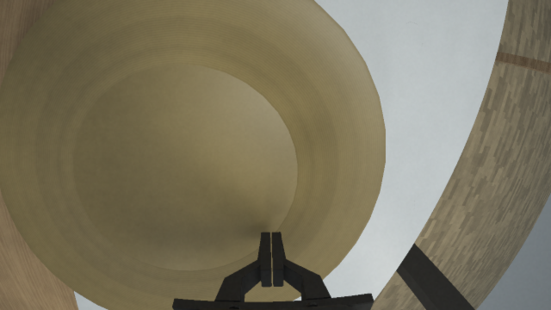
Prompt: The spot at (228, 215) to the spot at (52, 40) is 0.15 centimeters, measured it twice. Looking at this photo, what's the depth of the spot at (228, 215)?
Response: 15.8 centimeters

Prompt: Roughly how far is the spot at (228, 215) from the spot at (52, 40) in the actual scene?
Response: 0.15 centimeters can't be right. It looks like about 13.5 centimeters.

